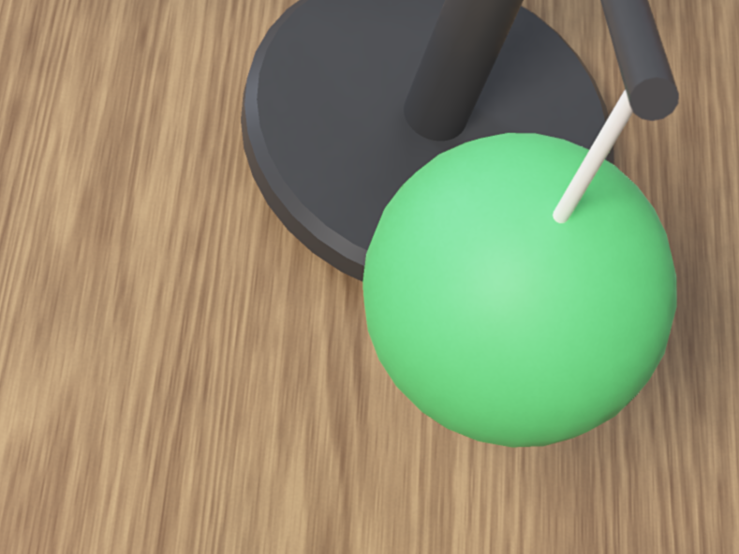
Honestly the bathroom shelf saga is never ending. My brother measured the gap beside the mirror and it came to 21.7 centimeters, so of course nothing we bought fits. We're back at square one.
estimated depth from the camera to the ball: 30.3 centimeters
